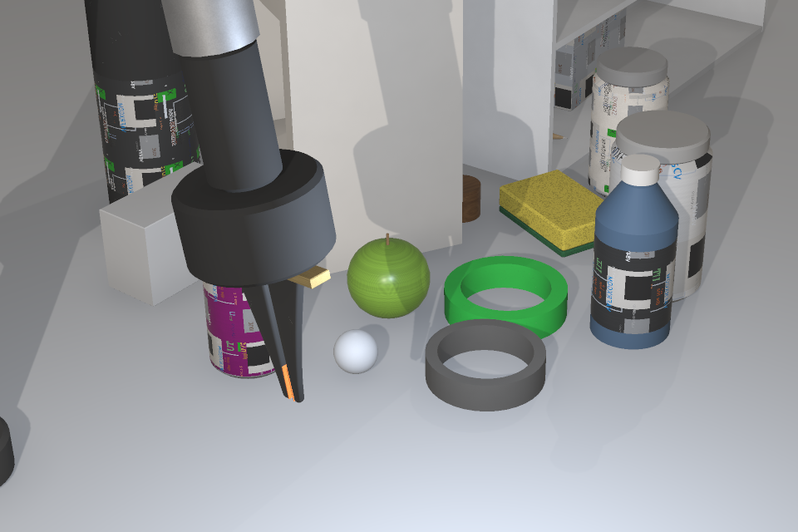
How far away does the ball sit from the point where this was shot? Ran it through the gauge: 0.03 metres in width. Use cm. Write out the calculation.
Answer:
Real size ≈ 3.0 cm (your figure)
Edges: (333, 351), (377, 351)
Size in pixels = 377 - 333 = 44 px
Focal length ≈ 1580 px
Distance = focal length × real size / size in pixels = 1580 × 3.0 / 44 = 107.7 cm
